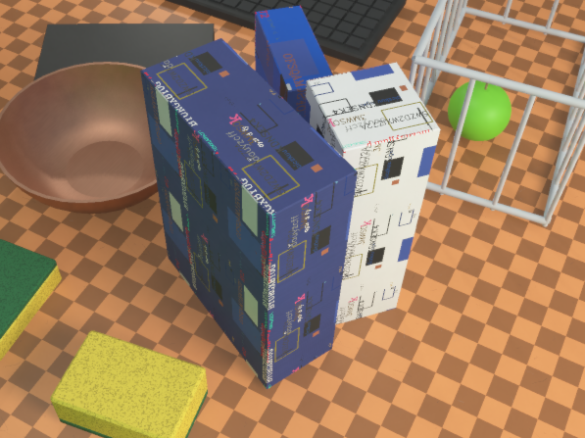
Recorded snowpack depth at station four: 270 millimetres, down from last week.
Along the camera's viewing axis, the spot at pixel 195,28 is 834 millimetres out.
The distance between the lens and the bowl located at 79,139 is 752 millimetres.
